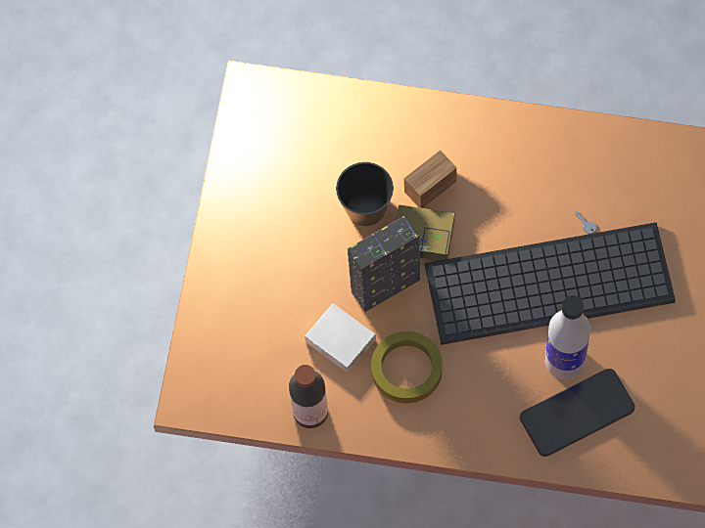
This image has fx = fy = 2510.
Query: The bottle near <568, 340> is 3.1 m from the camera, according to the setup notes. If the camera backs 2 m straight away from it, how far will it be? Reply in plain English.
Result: That would be 5.1 m.
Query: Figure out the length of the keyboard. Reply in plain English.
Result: Along its longest axis, the keyboard measures 0.31 m.
